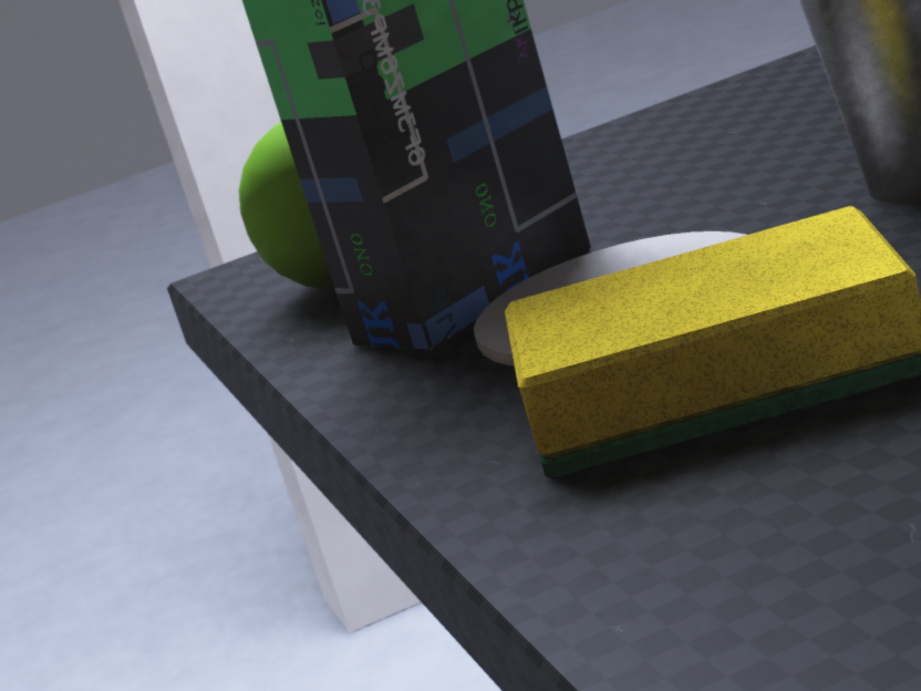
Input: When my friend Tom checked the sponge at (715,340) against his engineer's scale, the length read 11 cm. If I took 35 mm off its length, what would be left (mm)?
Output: 75 mm
